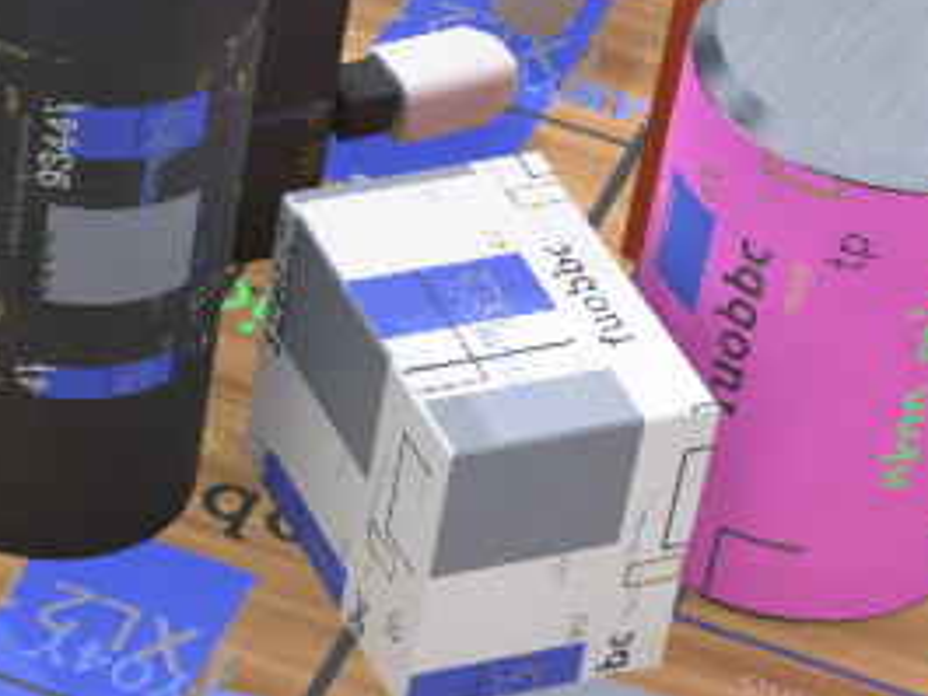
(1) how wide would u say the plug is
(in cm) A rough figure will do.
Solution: 2 cm.
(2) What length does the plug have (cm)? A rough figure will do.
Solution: 4 cm.
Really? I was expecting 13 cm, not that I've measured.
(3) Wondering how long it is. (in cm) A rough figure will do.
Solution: 4 cm.
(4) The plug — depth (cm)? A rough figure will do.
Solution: 105 cm.
